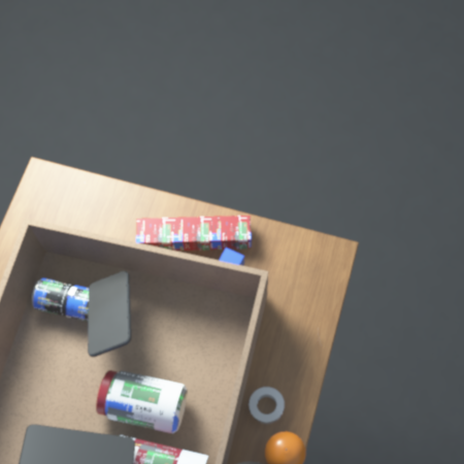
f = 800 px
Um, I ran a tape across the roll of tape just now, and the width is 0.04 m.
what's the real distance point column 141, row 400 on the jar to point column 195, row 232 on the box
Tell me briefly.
0.23 m

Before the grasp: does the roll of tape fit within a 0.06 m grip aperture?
yes

